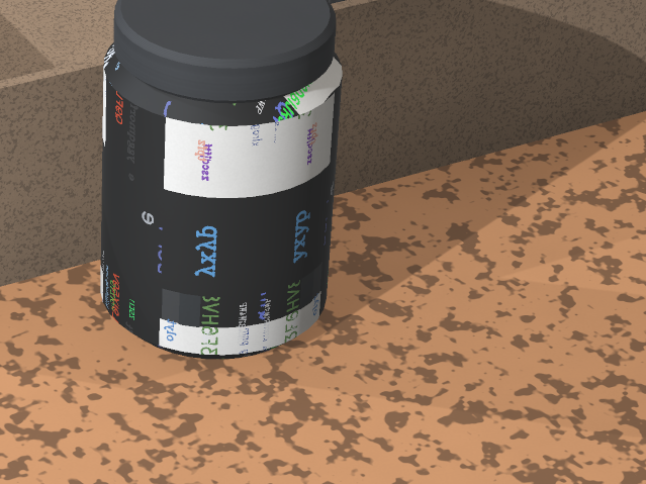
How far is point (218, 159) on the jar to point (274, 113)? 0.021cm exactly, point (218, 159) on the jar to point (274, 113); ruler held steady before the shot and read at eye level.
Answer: That 0.021cm doesn't fit this picture. I'd estimate 2.2cm.
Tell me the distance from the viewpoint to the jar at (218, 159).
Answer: 75.8cm
